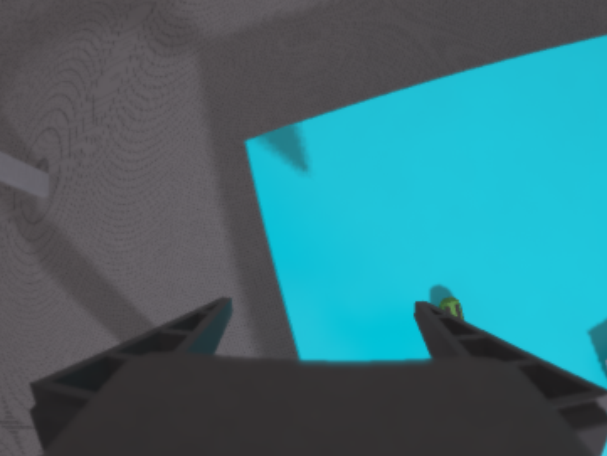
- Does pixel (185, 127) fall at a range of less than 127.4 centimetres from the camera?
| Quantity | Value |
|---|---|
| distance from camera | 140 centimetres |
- No
